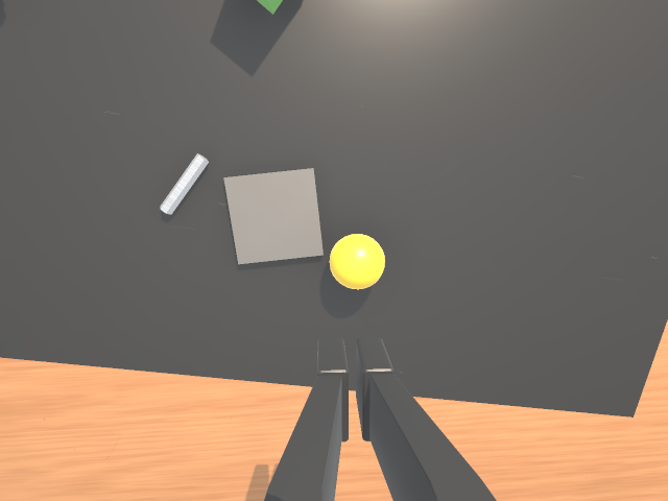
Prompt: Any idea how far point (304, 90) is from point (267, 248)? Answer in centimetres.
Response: 11.6 centimetres

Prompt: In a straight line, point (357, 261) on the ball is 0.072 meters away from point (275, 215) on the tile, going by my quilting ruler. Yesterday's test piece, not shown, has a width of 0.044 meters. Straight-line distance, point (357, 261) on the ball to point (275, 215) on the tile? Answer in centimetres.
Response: 7.2 centimetres

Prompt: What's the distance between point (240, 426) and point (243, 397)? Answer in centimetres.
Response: 2.9 centimetres

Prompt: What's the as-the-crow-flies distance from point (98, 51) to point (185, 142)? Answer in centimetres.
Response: 7.9 centimetres

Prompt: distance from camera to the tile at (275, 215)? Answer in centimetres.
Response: 26.7 centimetres

